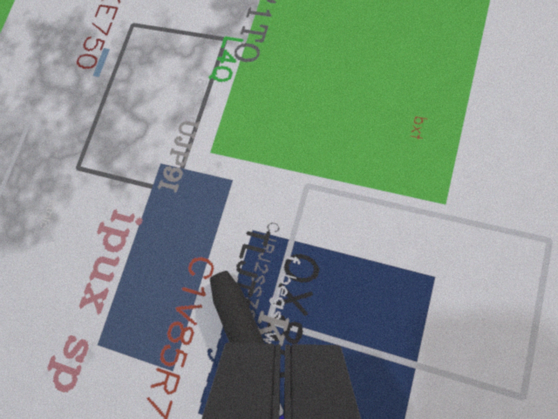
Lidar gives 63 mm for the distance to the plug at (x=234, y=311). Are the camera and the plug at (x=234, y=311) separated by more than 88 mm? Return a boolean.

false

